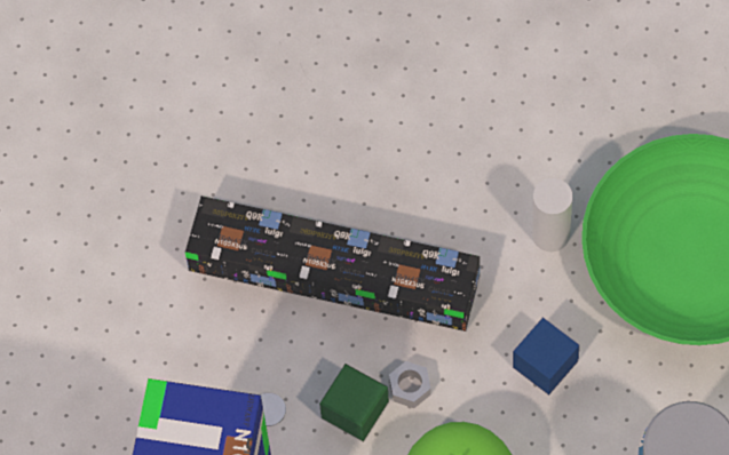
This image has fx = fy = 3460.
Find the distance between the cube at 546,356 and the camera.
Close to 2.3 m.
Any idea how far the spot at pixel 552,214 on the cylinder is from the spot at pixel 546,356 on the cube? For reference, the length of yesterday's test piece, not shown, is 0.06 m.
0.09 m or so.
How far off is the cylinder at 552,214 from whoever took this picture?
It's about 2.3 m away.
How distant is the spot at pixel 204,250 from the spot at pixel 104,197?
Looks like 0.1 m.
